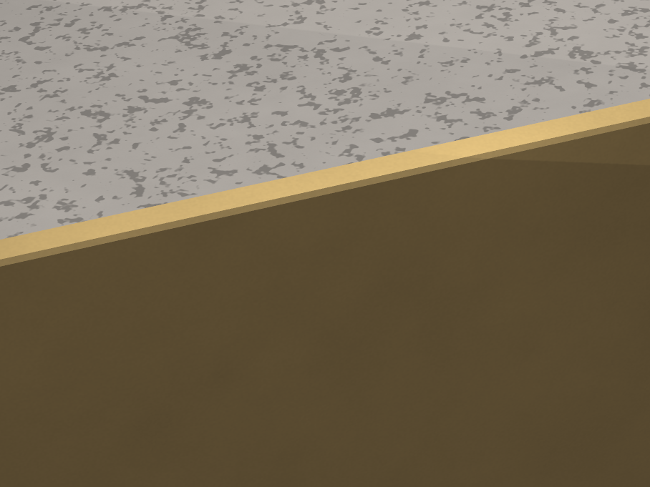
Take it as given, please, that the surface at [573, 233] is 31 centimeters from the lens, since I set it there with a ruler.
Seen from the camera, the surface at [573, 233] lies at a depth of 31 centimeters.
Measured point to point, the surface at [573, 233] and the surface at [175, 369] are 8 centimeters apart.
